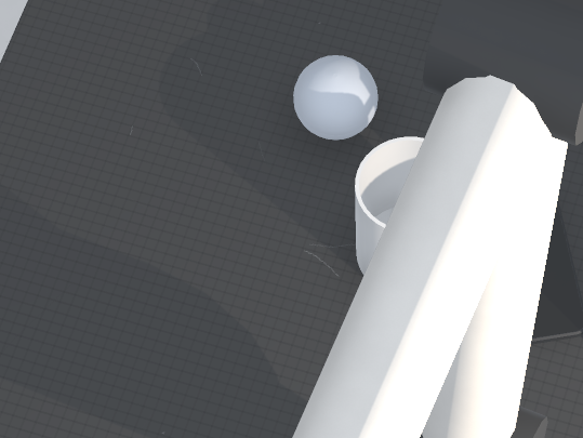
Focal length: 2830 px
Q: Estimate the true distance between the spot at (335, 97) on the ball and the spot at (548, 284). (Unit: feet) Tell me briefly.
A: ~0.7 ft
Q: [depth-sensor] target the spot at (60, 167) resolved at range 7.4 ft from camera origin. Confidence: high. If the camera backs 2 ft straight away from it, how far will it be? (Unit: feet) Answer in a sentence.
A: It works out to 9.4 ft.
